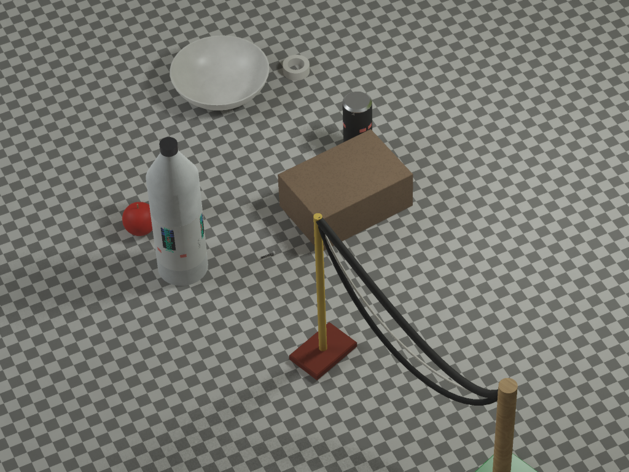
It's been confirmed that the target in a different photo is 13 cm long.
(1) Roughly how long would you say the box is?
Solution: I make the box about 22 cm.
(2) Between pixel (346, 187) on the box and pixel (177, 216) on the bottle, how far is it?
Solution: It comes to 33 cm.
